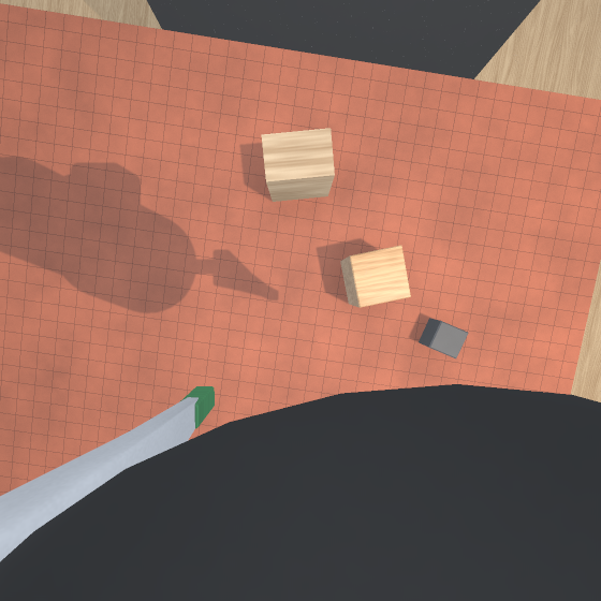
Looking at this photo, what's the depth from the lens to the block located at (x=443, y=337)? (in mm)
229
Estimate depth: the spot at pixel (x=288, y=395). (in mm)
255
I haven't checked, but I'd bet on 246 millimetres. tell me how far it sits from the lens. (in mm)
255
